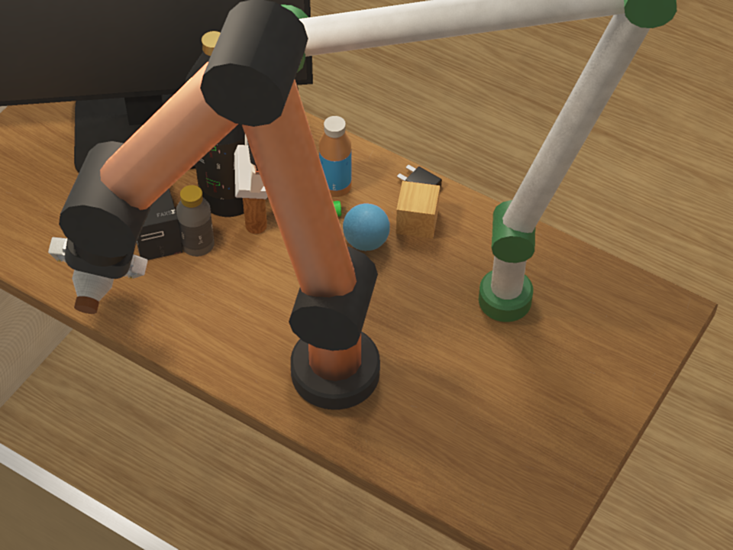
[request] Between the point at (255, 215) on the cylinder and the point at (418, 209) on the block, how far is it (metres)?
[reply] about 0.23 m
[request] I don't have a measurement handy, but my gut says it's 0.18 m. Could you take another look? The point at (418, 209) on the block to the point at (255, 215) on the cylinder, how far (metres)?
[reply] about 0.23 m
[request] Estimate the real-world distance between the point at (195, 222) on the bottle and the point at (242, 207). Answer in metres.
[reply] about 0.11 m
